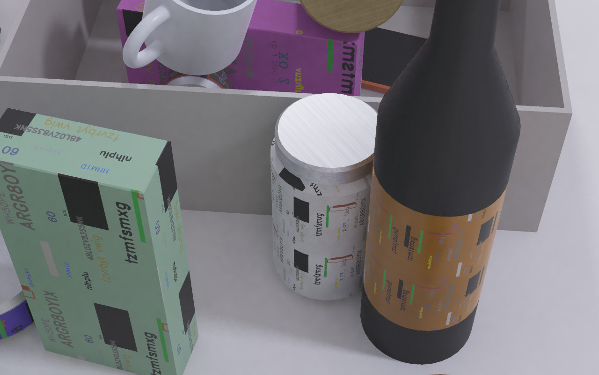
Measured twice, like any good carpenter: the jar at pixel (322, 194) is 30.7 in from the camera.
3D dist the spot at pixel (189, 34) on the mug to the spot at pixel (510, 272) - 15.1 in
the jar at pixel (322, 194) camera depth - 30.7 in
